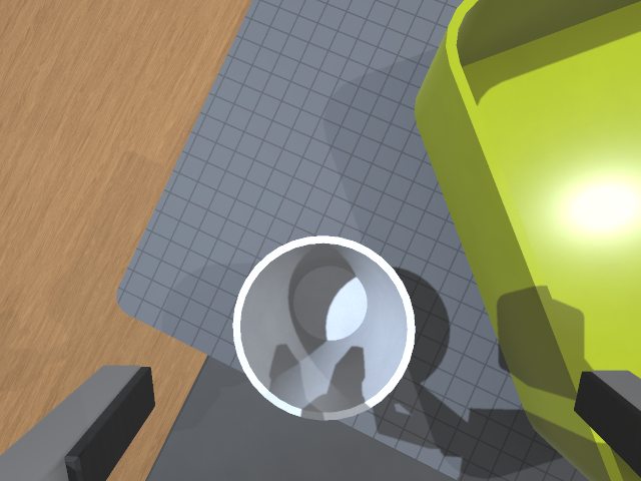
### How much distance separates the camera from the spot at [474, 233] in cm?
19

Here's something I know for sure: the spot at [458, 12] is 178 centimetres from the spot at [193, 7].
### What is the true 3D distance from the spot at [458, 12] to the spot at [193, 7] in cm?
178

